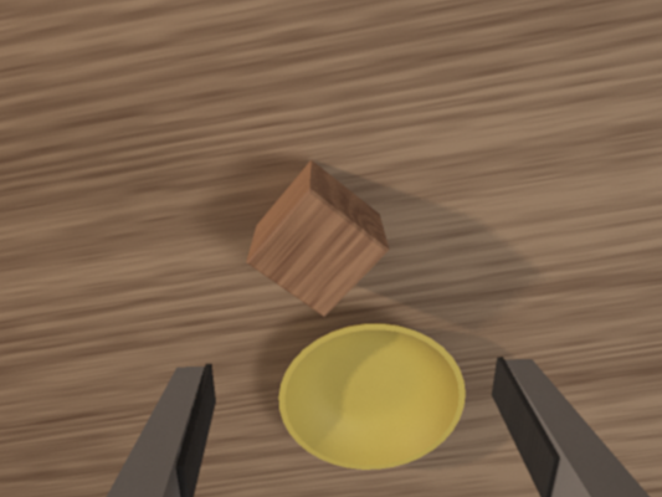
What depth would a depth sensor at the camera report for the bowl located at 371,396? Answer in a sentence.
Along the camera's viewing axis, the bowl located at 371,396 is 28.9 centimeters out.
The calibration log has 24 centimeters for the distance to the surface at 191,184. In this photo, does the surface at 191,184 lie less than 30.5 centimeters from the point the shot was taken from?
Yep.
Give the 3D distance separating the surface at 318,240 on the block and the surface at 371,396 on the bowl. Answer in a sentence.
The straight-line distance between the surface at 318,240 on the block and the surface at 371,396 on the bowl is 12 centimeters.
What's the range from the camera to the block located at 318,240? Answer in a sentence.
Relative to the camera, the block located at 318,240 sits at a depth of 20.8 centimeters.
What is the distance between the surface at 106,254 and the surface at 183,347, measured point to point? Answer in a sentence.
Taking depth into account, the surface at 106,254 and the surface at 183,347 are 6.3 centimeters apart.
